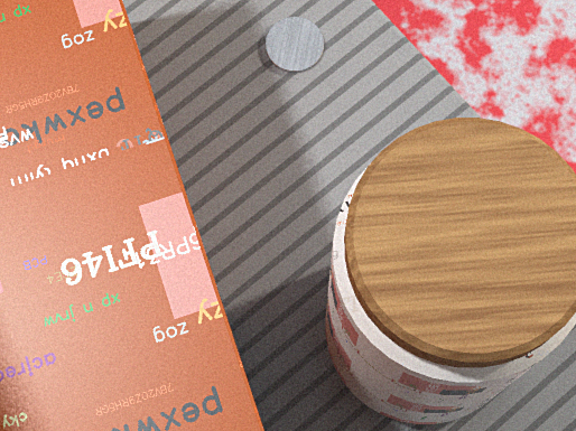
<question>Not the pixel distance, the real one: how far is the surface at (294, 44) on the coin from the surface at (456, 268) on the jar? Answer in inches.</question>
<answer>7.6</answer>
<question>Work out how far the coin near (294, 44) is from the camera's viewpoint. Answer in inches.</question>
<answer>19.5</answer>
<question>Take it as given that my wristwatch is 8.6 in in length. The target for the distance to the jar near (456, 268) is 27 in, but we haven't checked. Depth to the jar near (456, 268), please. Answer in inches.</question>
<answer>12.8</answer>
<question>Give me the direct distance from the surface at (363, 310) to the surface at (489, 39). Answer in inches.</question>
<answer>33.5</answer>
